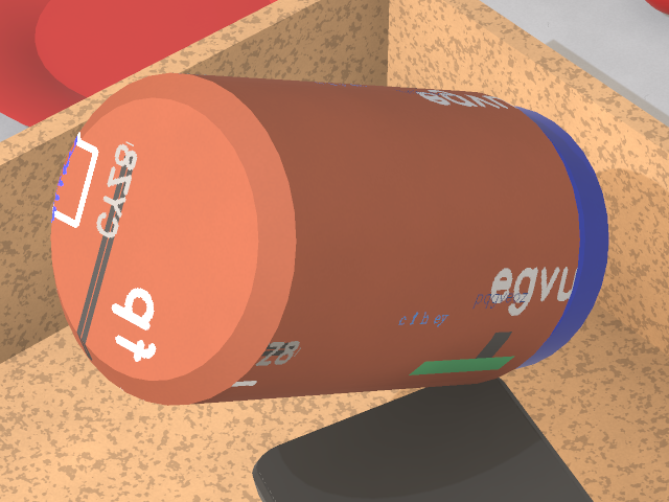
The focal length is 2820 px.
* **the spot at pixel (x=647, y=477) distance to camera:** 31 inches
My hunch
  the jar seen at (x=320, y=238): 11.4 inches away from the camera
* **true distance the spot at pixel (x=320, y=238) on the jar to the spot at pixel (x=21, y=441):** 7.4 inches
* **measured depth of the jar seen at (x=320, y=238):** 25.2 inches
